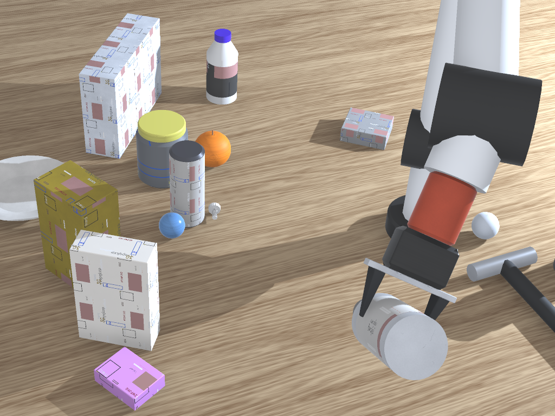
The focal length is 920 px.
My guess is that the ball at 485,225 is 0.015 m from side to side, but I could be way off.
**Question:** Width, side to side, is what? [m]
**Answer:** 0.041 m

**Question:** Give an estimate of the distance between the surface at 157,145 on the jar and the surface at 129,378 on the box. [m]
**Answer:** 0.424 m

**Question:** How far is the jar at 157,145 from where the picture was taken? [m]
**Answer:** 1.443 m

